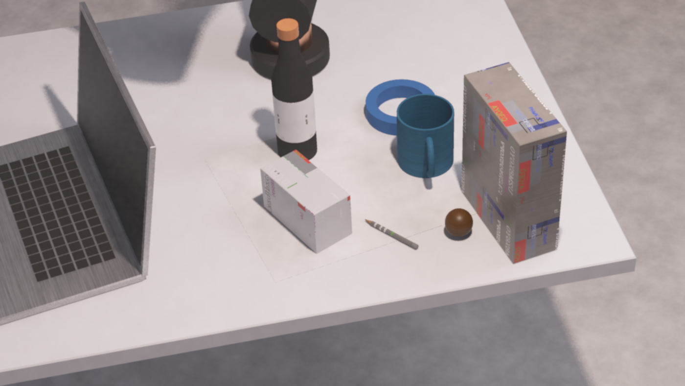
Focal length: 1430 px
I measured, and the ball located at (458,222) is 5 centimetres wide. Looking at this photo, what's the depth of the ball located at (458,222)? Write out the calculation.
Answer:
Physical size ≈ 5.0 cm (given)
Edges: (445, 222), (472, 222)
Size in the image = 472 − 445 = 27 px
Distance from the camera = focal length × physical size ÷ size in the image = 1430 × 5.0 ÷ 27 = 264.8 cm
